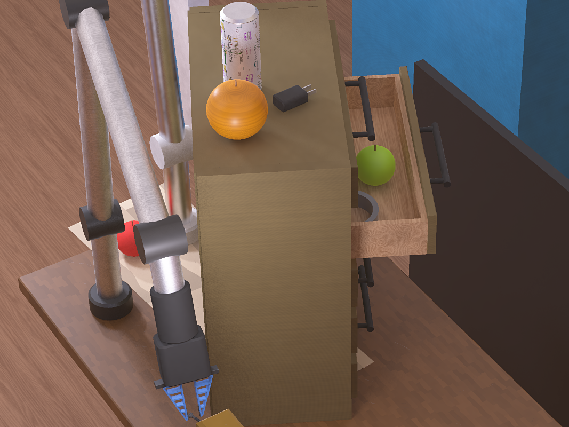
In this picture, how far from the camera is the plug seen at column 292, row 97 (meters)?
2.56
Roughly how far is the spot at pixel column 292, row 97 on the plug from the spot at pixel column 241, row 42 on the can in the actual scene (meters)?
0.11
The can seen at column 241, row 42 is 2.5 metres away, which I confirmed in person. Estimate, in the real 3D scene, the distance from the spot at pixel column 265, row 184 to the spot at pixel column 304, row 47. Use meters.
0.3
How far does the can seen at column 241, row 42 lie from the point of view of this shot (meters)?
2.5
